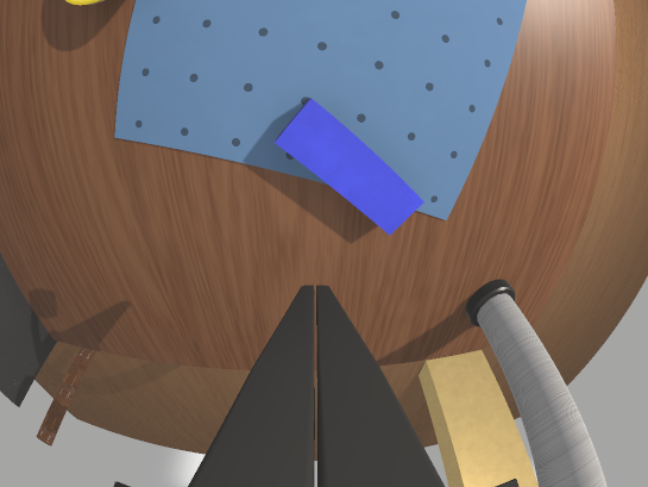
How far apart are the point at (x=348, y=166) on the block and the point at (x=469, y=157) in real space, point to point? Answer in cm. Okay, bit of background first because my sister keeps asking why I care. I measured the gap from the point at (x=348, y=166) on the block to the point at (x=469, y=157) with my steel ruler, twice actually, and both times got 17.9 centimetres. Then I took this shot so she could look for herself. 17.9 centimetres
